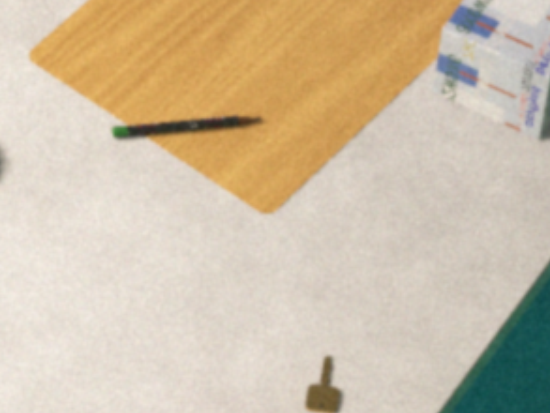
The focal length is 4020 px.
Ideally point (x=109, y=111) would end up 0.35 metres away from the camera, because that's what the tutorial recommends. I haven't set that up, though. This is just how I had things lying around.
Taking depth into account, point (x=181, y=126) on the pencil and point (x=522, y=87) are 0.31 metres apart.
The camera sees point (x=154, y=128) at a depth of 3.59 metres.
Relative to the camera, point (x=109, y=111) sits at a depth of 3.61 metres.
